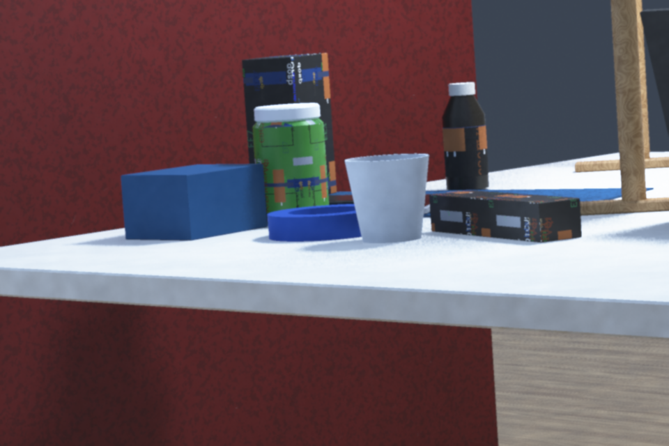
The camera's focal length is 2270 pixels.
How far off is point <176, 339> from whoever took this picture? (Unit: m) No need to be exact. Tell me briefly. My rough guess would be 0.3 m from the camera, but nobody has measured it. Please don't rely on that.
The camera is separated from point <176, 339> by 2.9 m.
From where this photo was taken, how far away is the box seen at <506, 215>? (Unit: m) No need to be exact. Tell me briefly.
Measured from the camera, the box seen at <506, 215> is 2.1 m away.
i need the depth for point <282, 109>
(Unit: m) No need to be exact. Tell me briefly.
The distance from the camera to point <282, 109> is 2.3 m.
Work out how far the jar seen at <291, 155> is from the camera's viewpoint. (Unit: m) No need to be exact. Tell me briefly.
The z-distance from the camera to the jar seen at <291, 155> is 2.3 m.
